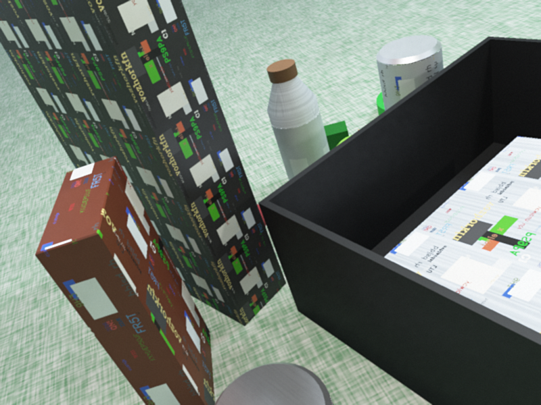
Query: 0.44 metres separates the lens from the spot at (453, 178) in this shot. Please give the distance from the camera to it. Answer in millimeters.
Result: 440 mm
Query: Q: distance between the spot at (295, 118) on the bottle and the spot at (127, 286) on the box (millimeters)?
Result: 245 mm
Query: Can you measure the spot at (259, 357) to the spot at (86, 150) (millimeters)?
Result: 198 mm
